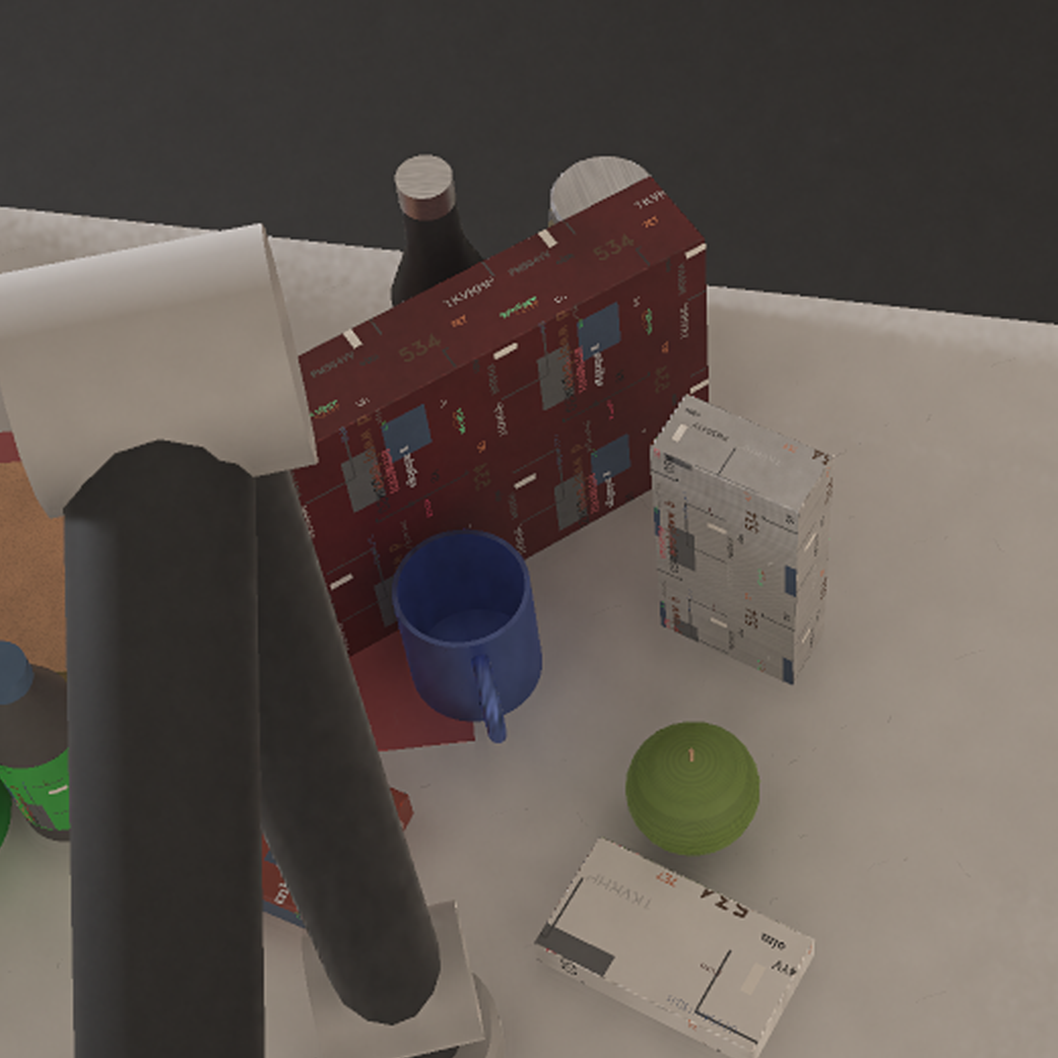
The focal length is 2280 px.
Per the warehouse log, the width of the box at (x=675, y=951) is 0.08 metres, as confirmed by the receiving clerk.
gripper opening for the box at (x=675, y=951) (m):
0.08
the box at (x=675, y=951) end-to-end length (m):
0.14
